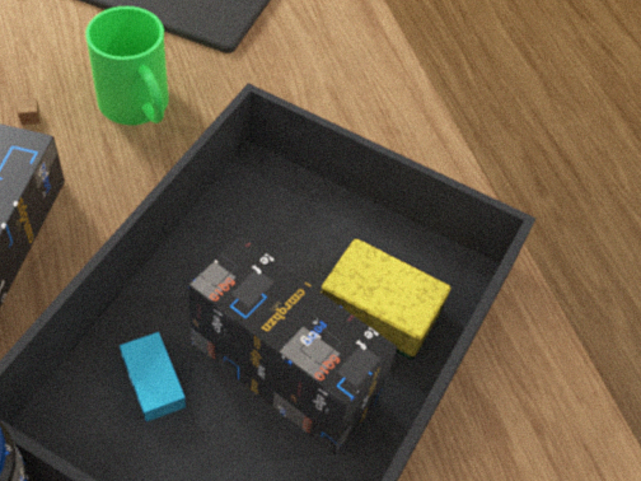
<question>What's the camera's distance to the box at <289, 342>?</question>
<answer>661 mm.</answer>
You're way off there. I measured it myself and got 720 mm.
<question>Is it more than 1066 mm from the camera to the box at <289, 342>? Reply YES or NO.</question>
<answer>NO.</answer>
